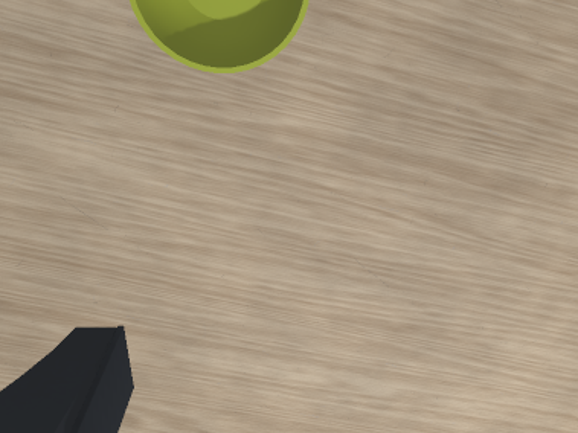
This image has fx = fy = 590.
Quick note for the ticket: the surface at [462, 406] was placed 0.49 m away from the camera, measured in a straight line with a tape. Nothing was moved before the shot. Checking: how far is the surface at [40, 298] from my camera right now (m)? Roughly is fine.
0.43 m
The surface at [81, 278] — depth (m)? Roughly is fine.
0.42 m
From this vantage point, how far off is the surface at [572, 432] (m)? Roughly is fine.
0.51 m
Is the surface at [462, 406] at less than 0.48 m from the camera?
No
